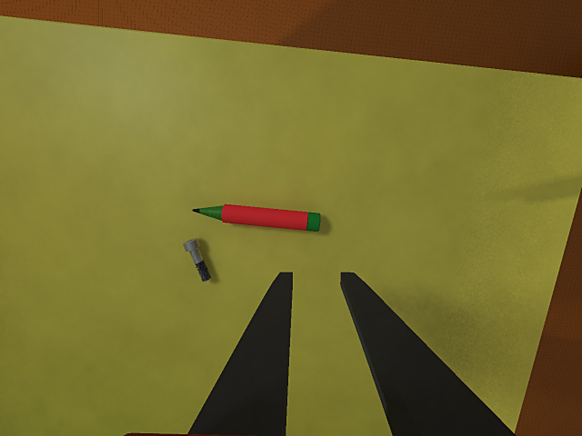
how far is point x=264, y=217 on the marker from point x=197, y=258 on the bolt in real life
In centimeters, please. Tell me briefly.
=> 7.9 cm
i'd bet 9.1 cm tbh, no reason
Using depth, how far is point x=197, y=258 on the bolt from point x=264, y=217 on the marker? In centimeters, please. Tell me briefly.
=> Around 7.9 cm, point to point.
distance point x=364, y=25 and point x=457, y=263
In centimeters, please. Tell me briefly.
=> 119 cm or so.
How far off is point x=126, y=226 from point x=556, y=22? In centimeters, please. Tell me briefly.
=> Approximately 170 cm.
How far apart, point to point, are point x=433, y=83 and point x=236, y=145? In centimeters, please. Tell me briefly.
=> Approximately 19.1 cm.
